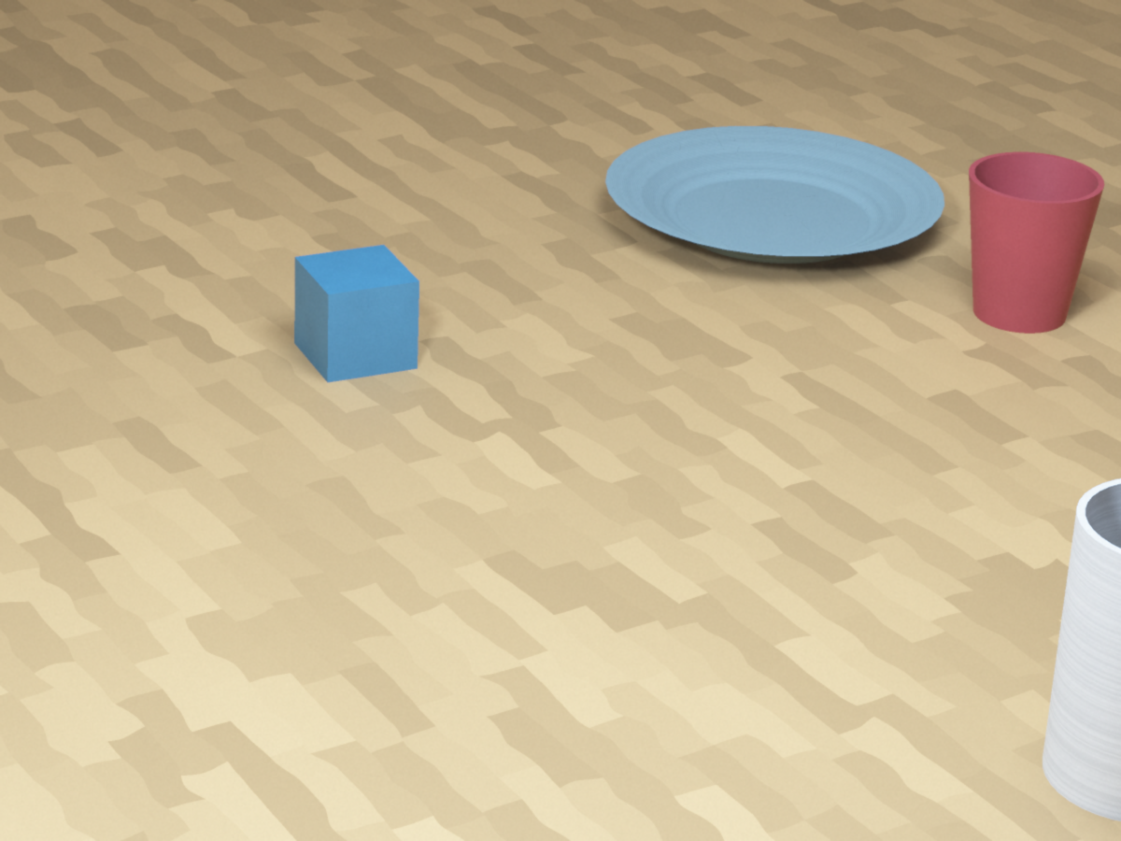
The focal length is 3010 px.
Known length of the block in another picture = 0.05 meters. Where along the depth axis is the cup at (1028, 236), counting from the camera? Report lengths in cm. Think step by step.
Physical size ≈ 9.4 cm
Edges: (1036, 152), (1036, 333)
Size in pixels = 333 - 152 = 181 px
Distance = focal length * physical size / size in pixels = 3010 * 9.4 / 181 = 156.3 cm
